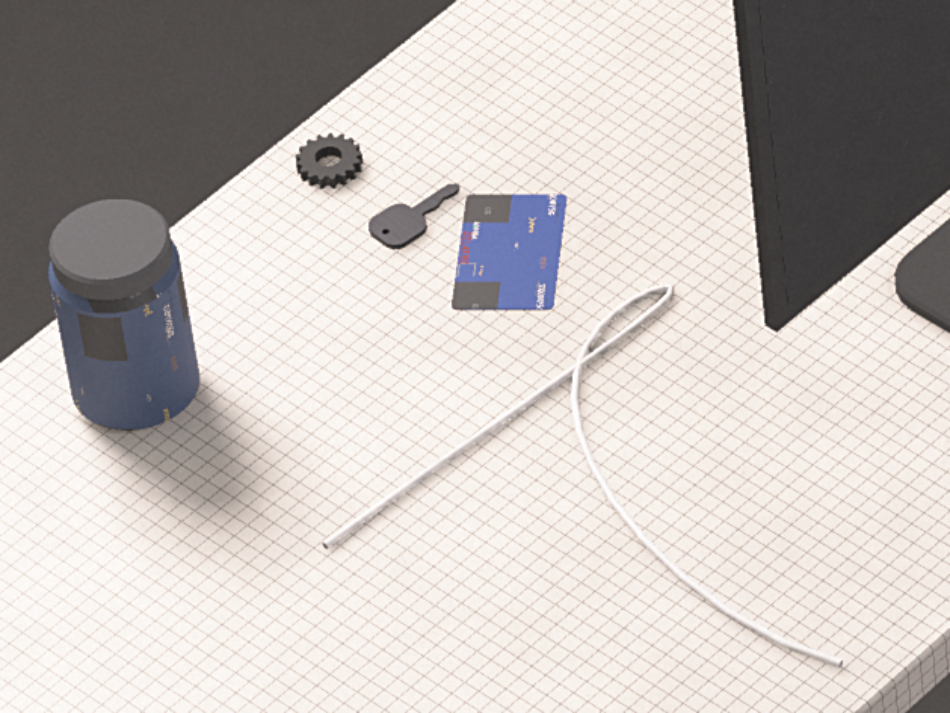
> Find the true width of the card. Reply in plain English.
Around 5 centimeters across.
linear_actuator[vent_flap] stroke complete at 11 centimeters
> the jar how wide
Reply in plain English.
It's about 7 centimeters across.
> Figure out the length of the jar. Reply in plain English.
About 12 centimeters.
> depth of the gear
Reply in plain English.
Its depth is about 413 centimeters.
